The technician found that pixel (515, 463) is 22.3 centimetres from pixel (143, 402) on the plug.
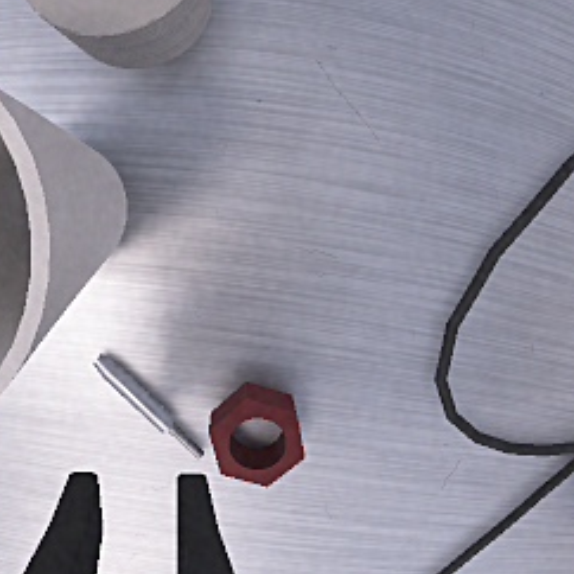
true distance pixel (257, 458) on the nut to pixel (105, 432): 8.5 centimetres
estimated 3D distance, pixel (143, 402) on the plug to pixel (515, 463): 22.3 centimetres
